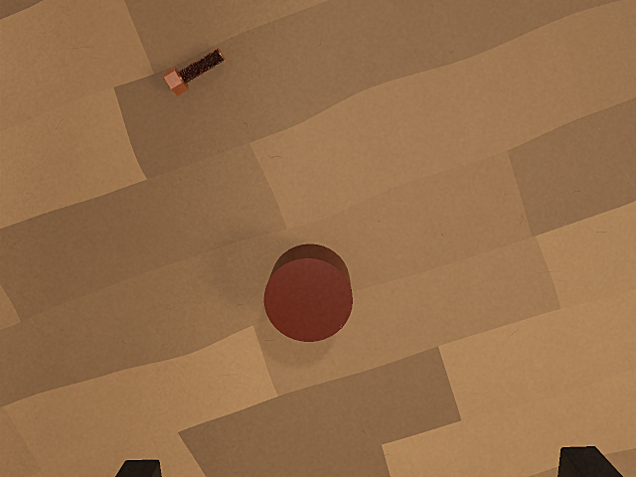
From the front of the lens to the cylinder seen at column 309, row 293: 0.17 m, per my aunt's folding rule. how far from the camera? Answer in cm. 17 cm
